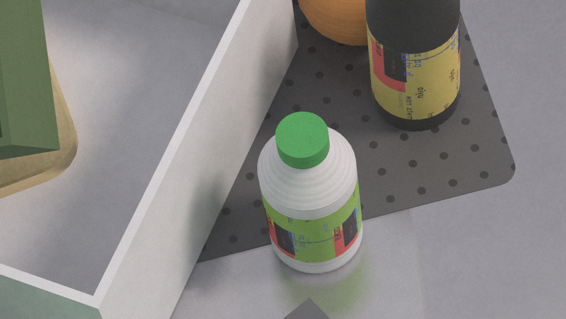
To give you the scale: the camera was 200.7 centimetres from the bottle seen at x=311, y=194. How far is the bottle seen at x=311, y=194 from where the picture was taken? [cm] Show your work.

Depth ≈ 200.7 cm (as stated)
Answer: 200.7 cm
